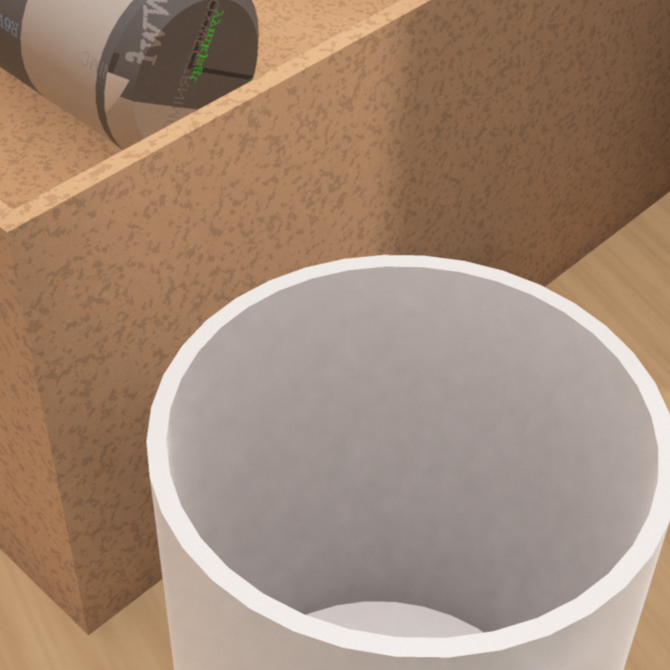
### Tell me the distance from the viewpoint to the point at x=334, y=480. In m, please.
~0.276 meters.

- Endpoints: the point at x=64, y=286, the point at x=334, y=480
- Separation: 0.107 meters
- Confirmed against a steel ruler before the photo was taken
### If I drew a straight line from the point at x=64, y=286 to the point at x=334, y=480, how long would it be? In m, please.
0.107 meters.

